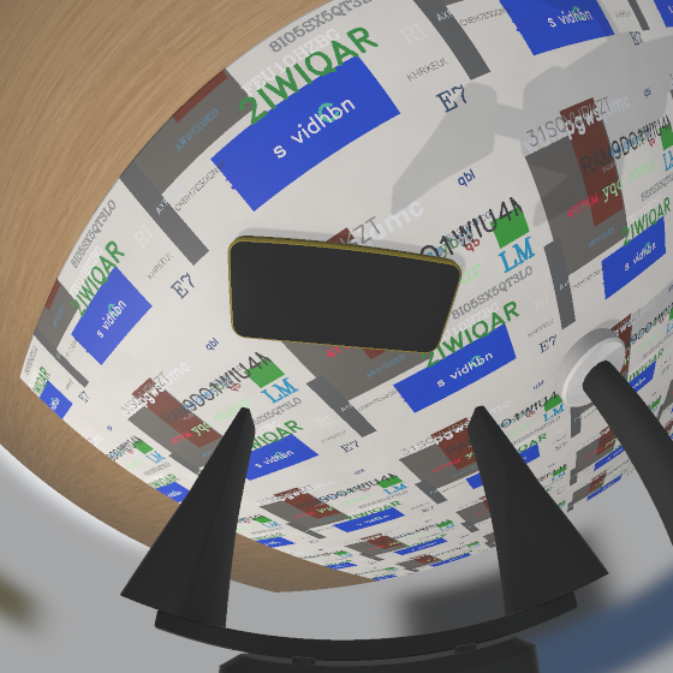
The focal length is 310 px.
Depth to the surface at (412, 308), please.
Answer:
20 cm
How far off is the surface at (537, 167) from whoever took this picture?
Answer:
15 cm
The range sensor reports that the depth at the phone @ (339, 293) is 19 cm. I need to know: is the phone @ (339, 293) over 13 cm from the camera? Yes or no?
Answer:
Yes
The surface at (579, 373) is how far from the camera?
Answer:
22 cm
